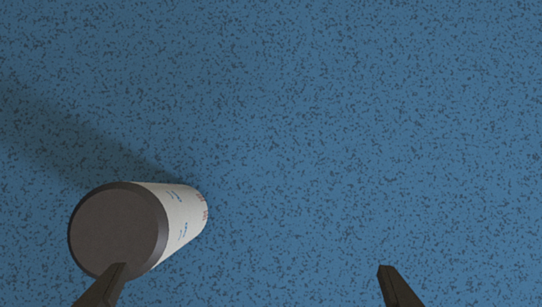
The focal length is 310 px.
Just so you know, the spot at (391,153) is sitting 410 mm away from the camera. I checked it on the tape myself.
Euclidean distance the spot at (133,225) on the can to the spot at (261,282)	219 mm.
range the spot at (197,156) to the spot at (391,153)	252 mm.
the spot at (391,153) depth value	410 mm.
